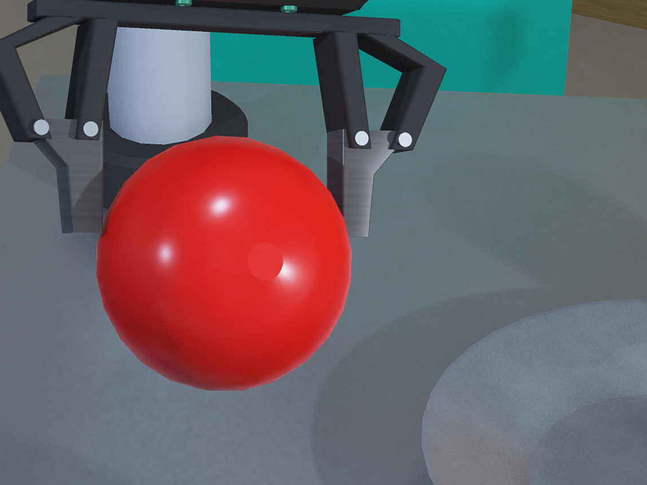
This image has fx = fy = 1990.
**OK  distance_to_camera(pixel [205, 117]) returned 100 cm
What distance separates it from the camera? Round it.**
Depth: 100 cm.

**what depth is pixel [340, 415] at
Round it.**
86 cm from the camera.

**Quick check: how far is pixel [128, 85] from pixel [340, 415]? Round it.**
It comes to 22 cm.

